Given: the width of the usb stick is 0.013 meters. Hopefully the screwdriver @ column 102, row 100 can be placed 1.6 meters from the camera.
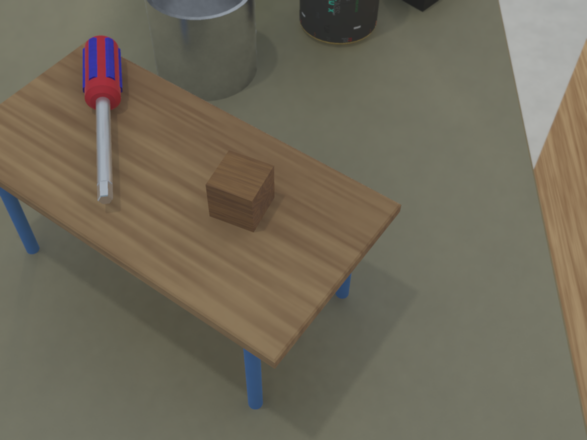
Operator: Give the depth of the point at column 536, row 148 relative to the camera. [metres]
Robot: 1.73
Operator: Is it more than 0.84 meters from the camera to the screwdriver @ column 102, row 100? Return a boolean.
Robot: False
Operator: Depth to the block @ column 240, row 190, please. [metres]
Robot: 0.37
